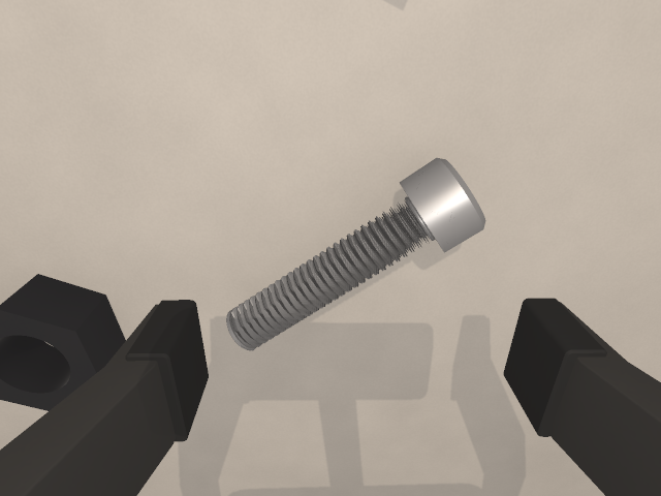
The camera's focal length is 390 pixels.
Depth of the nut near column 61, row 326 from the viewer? about 12 cm
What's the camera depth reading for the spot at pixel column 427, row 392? about 17 cm
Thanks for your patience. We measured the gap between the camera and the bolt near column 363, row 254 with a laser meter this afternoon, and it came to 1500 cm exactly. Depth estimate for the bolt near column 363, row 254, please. About 12 cm, going by the photo. Is 1500 cm a typo?
